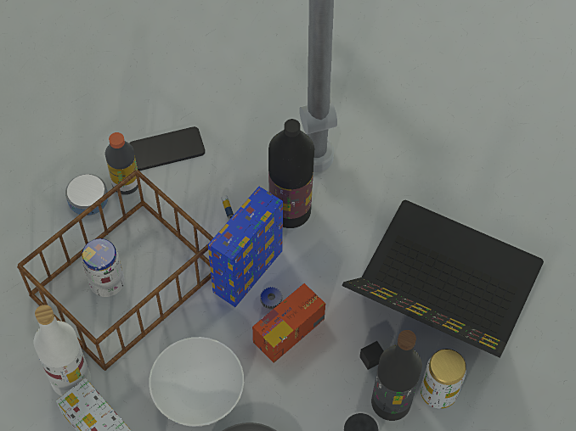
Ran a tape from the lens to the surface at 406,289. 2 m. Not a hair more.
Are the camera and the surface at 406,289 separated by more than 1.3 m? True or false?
True

